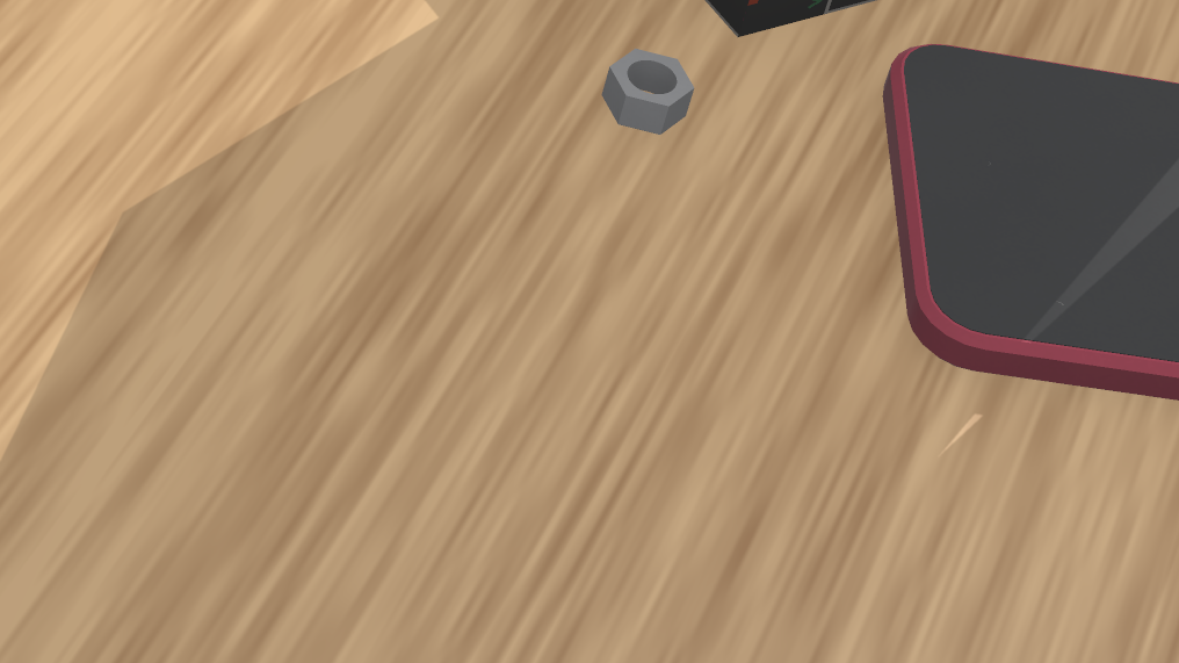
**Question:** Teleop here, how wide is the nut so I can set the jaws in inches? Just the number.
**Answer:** 0.6

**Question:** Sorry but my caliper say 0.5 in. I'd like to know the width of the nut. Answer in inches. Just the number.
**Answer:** 0.5

